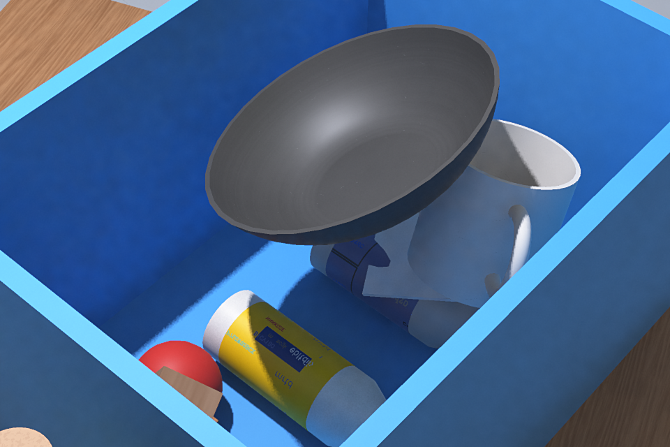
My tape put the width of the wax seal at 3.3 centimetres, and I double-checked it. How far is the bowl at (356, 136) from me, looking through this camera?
Approx. 81.6 centimetres.
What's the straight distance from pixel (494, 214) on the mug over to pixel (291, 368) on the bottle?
Approx. 16.6 centimetres.
